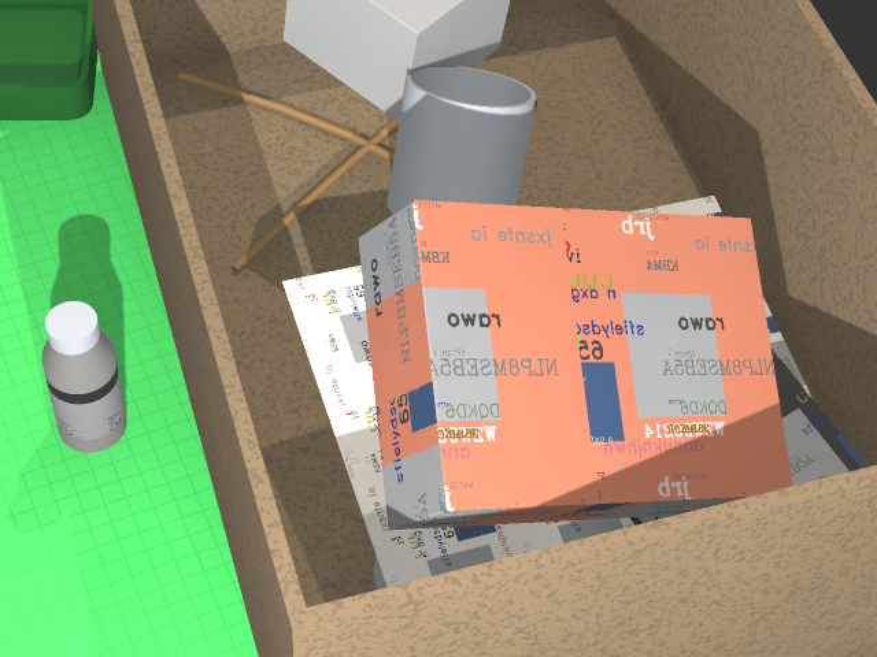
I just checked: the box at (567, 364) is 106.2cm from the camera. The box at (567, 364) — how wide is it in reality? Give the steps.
Distance from the camera: about 106.2 cm (as stated)
Edges: (371, 367), (769, 345)
Size in pixels = sqrt((769 - 371)^2 + (367 - 345)^2) = 399 px
Focal length: about 1690 px
Real size = distance from the camera * size in pixels / focal length = 106.2 * 399 / 1690 = 25.1 cm
